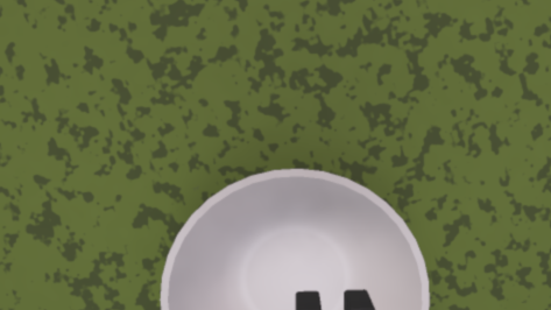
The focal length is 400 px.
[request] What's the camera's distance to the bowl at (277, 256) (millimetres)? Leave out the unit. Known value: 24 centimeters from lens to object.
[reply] 240
